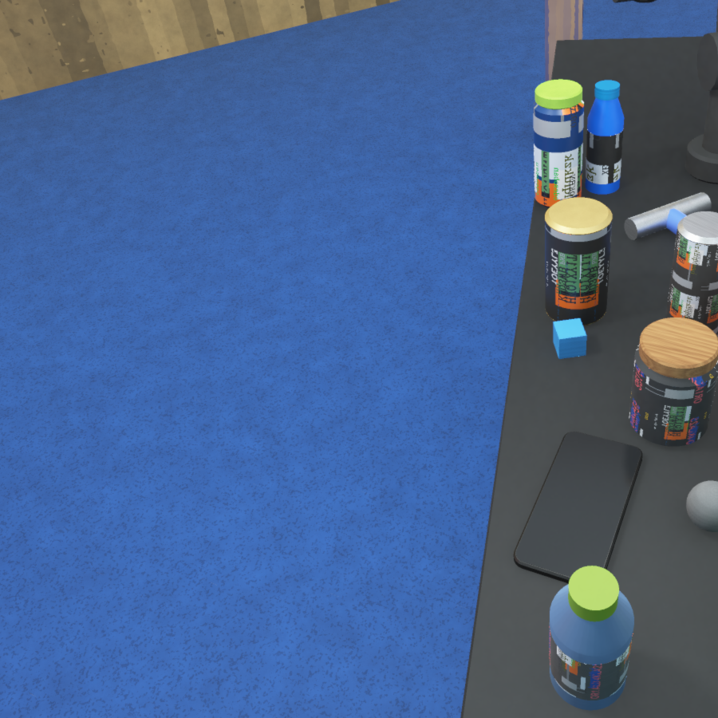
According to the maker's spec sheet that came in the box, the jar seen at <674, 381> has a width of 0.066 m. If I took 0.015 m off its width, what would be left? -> 0.051 m
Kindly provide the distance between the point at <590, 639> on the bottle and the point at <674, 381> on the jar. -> 0.234 m
